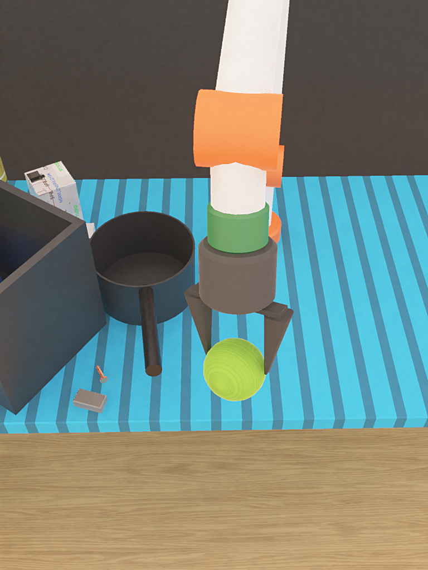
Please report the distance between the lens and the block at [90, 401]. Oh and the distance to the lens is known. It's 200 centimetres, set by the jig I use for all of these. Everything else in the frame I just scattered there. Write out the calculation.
Distance = 200.0 cm (as stated)
Answer: 200.0 cm
